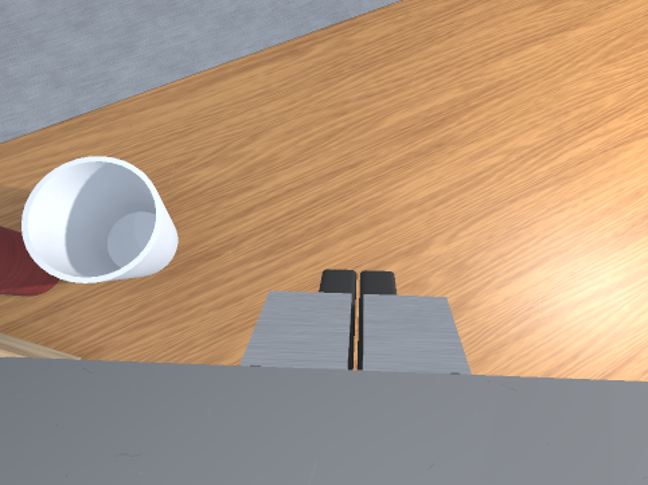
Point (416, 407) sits 6 cm from the camera.
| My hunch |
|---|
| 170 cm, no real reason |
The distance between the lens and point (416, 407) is 6 cm.
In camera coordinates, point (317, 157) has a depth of 34 cm.
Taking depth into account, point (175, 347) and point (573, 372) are 29 cm apart.
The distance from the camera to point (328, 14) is 109 cm.
